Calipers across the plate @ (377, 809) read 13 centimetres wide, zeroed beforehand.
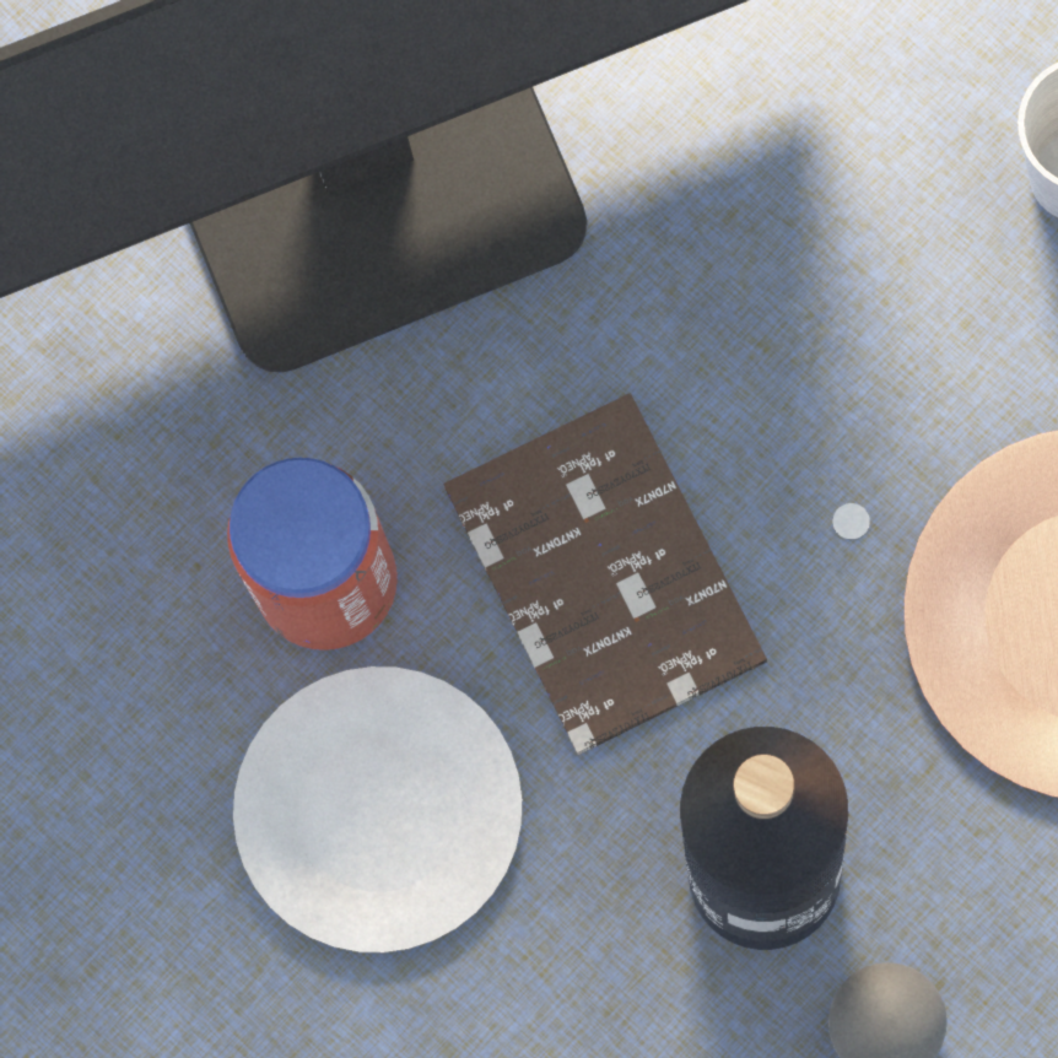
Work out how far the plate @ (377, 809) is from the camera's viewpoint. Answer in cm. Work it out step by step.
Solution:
Actual size ≈ 13.0 cm (given)
Endpoints: (233, 809), (521, 809)
Size in the image = 521 - 233 = 288 px
Focal length ≈ 4200 px
Distance from the camera = focal length * actual size / size in the image = 4200 * 13.0 / 288 = 189.6 cm
